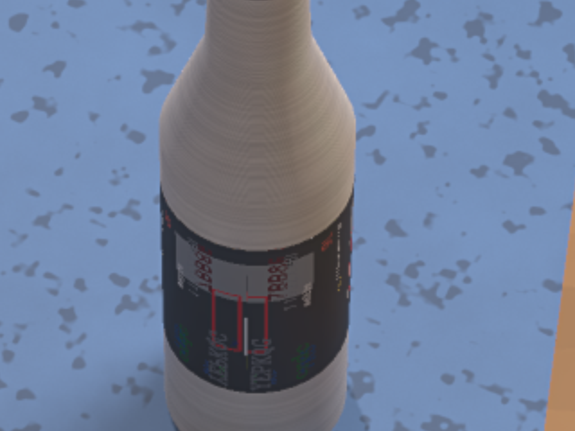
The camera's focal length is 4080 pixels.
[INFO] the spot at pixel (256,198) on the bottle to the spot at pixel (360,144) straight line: 0.2 meters
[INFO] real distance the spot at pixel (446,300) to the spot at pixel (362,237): 0.04 meters
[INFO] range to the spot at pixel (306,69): 1.2 meters
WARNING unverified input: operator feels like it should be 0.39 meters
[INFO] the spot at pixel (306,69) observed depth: 1.2 meters
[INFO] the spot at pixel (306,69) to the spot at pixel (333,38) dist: 0.24 meters
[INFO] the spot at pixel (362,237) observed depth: 1.39 meters
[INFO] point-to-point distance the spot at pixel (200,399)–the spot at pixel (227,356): 0.03 meters
